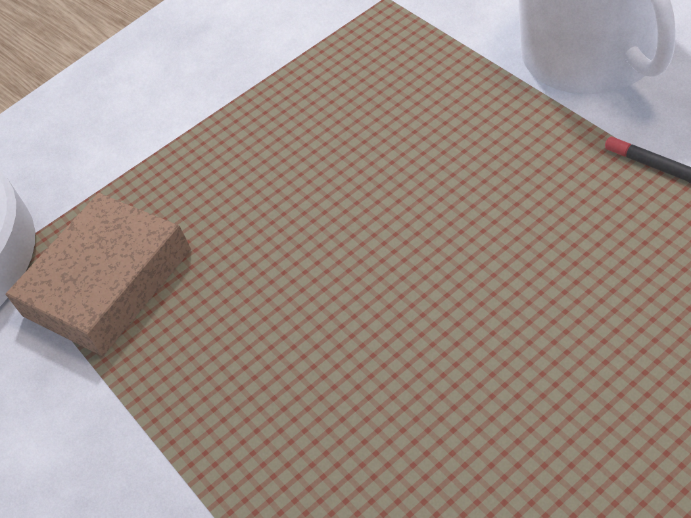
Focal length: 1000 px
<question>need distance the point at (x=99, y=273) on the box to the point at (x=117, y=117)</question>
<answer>Approximately 16 centimetres.</answer>
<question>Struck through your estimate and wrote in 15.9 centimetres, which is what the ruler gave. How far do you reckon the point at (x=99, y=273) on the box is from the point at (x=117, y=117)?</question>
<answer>15.9 centimetres.</answer>
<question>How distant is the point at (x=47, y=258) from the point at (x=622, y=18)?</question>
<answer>Approximately 36.1 centimetres.</answer>
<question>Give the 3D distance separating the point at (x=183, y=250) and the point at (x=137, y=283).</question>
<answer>Approximately 3.8 centimetres.</answer>
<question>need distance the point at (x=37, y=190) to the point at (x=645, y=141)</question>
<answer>Approximately 38.7 centimetres.</answer>
